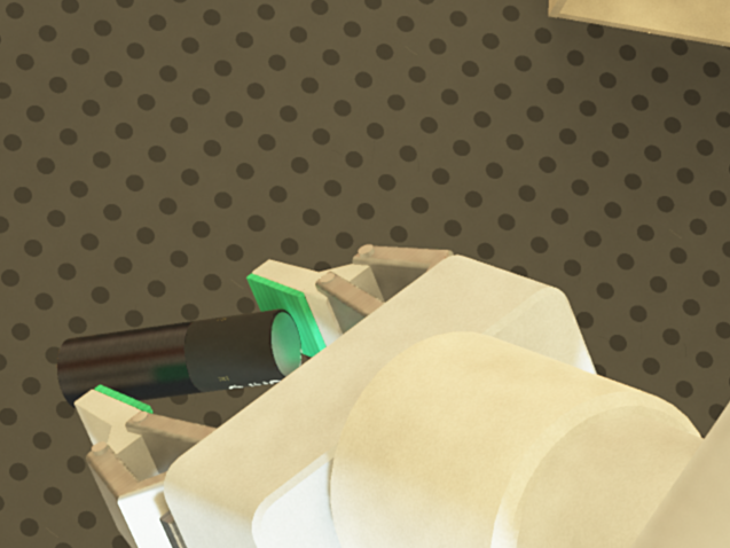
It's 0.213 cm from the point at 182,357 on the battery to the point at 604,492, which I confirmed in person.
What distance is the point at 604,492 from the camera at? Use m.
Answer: 1.098m
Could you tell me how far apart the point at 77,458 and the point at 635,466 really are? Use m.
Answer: 1.434m
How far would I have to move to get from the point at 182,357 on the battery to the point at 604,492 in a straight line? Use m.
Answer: Roughly 0.213m. The 0.213 cm figure must have the wrong number or unit.
